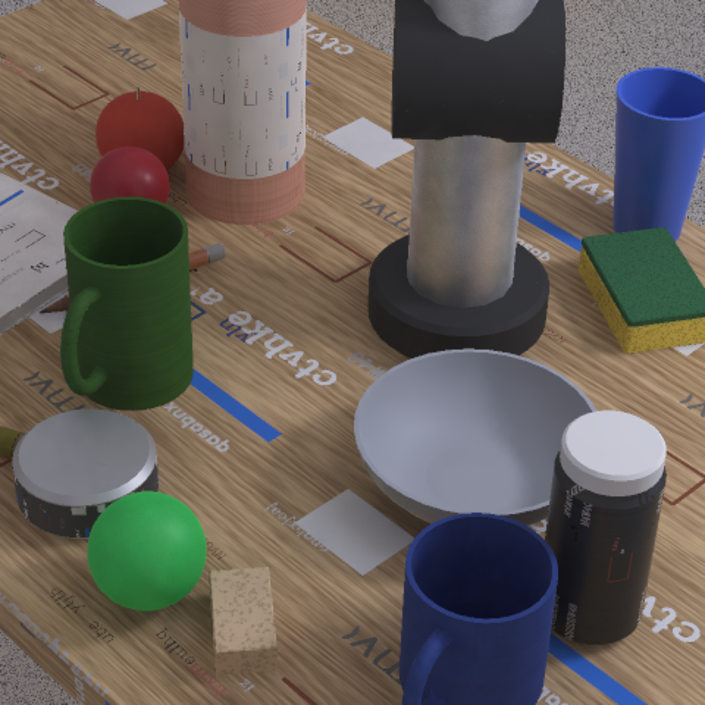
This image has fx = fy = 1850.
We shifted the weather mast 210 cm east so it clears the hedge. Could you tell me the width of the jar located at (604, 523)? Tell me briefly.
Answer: Close to 5.7 cm.
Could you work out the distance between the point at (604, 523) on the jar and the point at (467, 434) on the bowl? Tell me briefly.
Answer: Roughly 20.9 cm.
